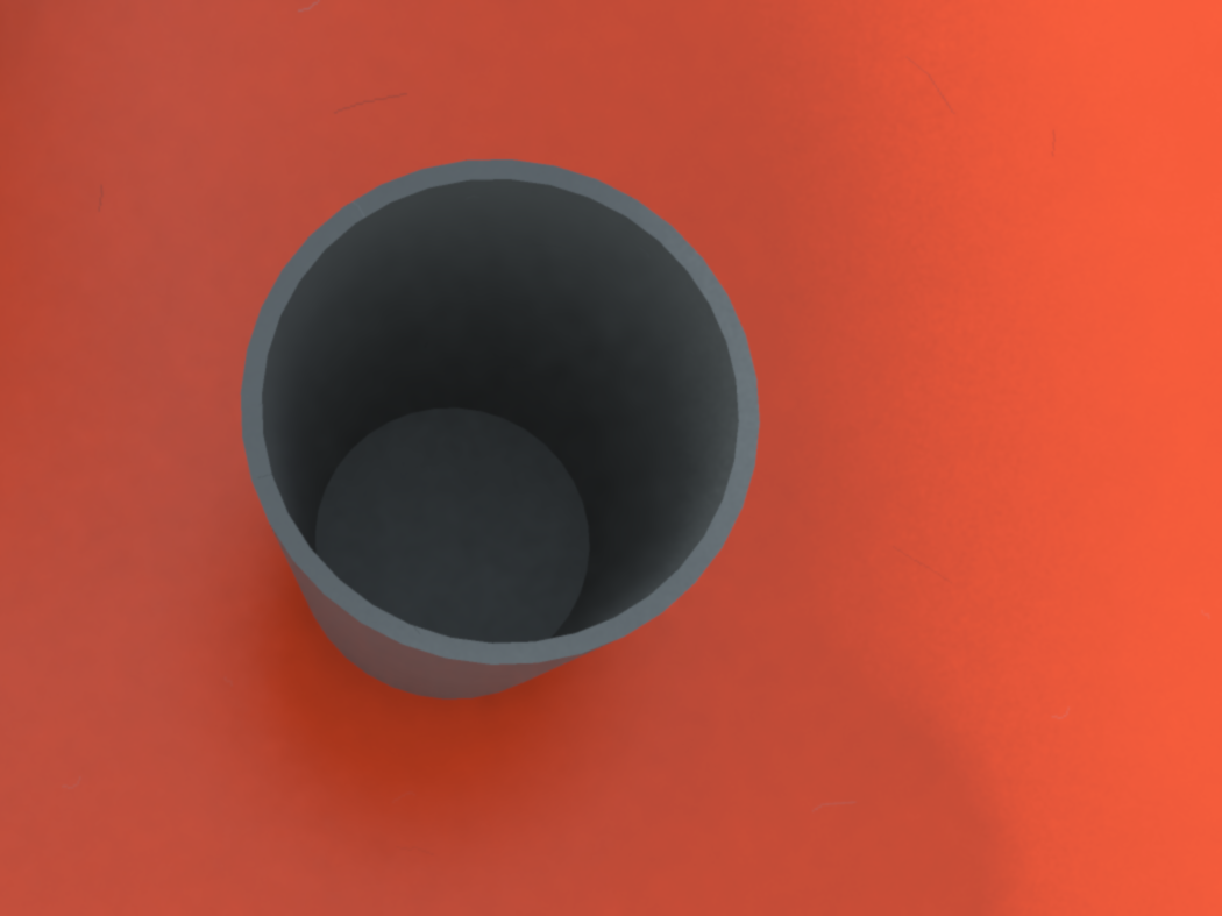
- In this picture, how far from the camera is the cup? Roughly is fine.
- About 61 cm
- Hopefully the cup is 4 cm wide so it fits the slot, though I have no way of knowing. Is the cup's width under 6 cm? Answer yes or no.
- No
